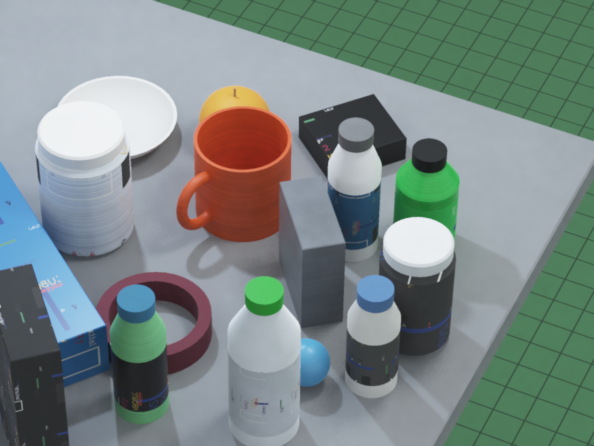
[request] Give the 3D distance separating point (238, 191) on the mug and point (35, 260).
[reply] About 0.19 metres apart.
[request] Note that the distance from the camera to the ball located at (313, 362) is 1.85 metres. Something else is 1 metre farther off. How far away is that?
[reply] That would be 2.85 metres.
